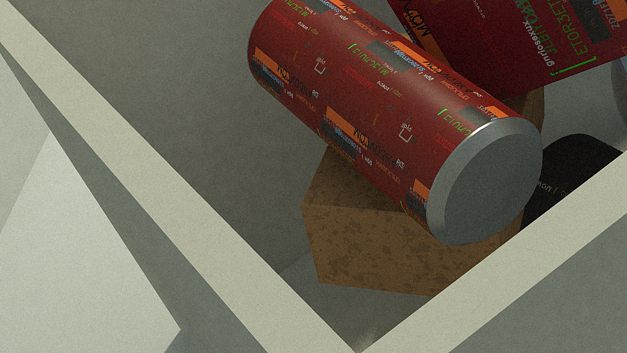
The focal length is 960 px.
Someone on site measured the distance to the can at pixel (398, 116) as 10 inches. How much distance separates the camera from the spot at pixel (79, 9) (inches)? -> 12.4 inches
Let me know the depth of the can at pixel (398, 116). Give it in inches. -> 10 inches
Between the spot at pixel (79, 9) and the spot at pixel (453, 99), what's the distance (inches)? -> 5.3 inches
